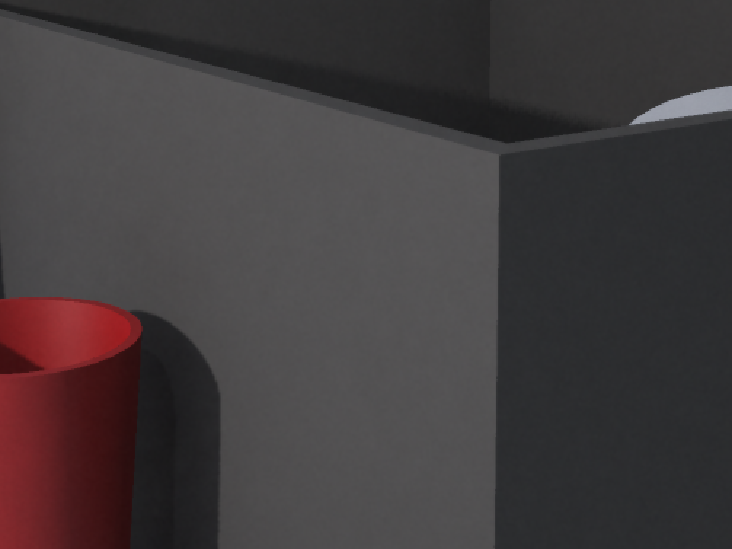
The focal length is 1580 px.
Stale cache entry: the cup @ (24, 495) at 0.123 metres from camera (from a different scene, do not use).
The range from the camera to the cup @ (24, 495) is 0.391 metres.
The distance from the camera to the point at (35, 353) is 0.442 metres.
